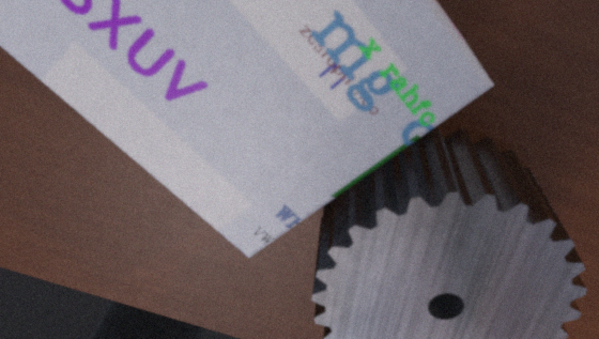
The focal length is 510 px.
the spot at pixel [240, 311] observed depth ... 12.1 cm
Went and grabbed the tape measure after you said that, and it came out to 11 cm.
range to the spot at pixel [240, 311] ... 11 cm
